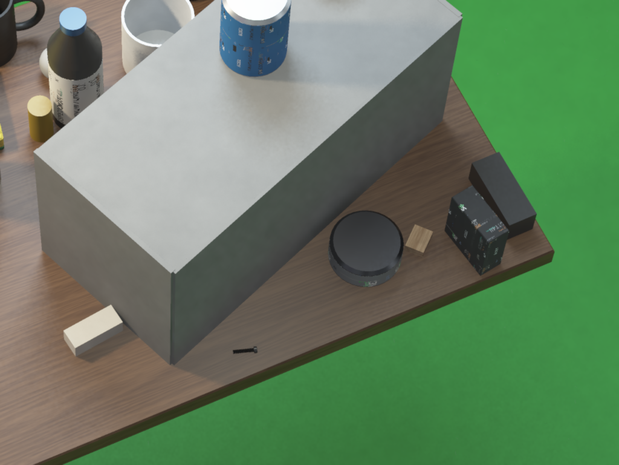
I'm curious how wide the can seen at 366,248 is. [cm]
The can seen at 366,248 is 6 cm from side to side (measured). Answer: 6 cm
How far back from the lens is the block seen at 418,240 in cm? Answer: 202 cm
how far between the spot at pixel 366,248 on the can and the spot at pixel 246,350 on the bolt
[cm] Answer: 13 cm
